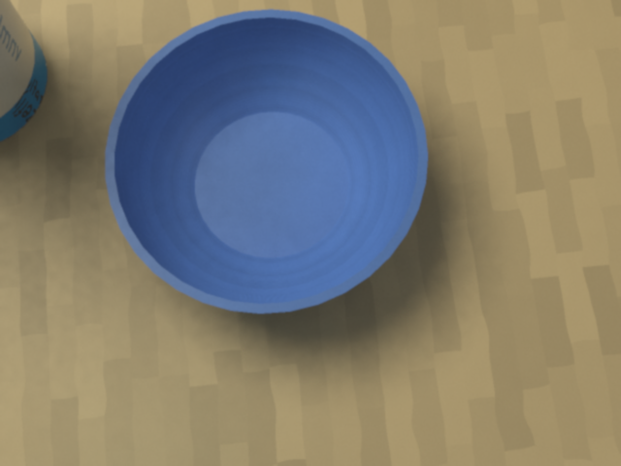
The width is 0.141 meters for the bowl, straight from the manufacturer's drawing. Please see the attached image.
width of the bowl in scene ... 0.141 meters.
